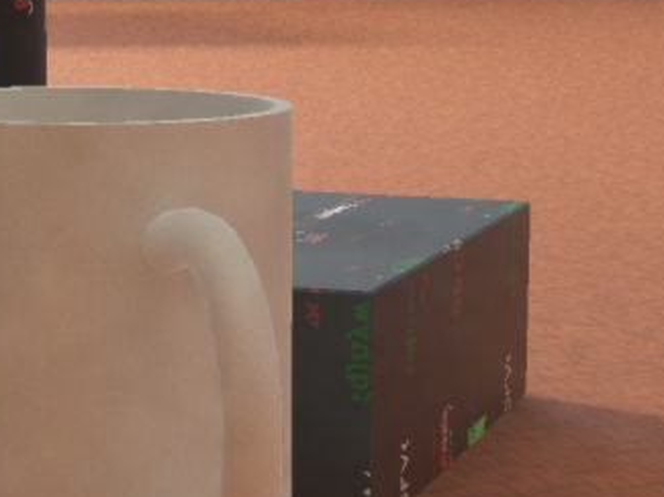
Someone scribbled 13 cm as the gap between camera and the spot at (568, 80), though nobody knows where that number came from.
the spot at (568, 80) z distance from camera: 194.4 cm
